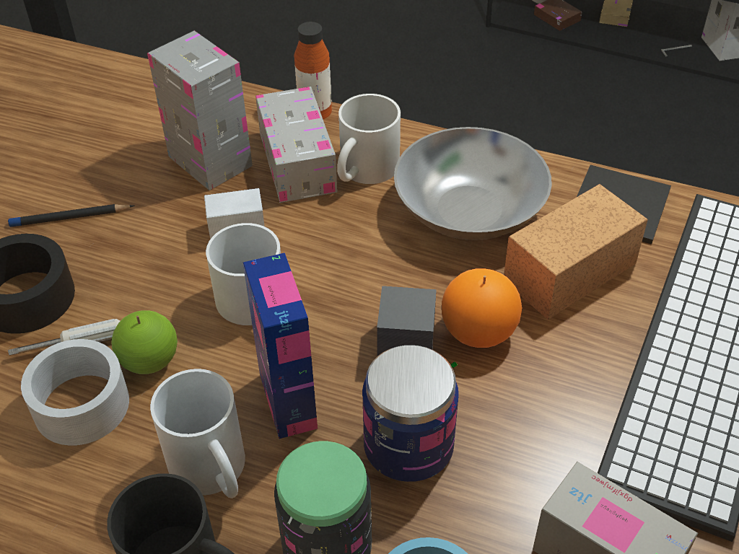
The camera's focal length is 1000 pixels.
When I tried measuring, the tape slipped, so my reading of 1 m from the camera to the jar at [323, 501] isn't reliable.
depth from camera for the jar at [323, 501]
0.804 m.

